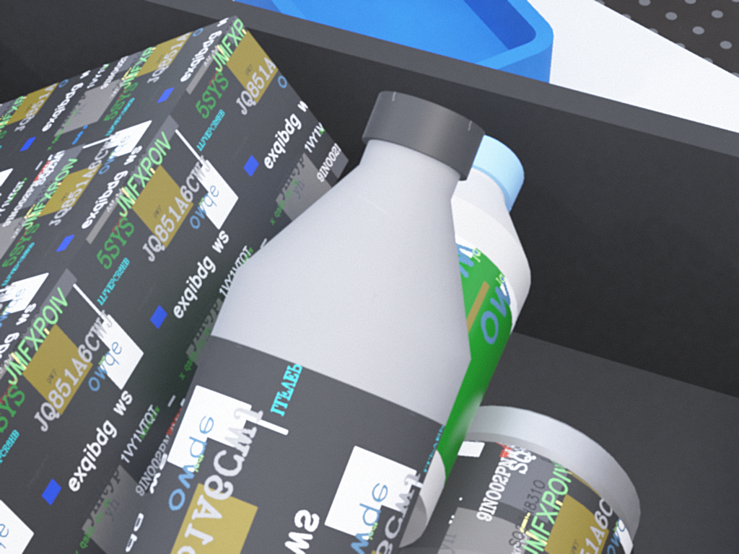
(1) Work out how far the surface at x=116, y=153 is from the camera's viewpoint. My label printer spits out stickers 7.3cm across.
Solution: ~59.9cm
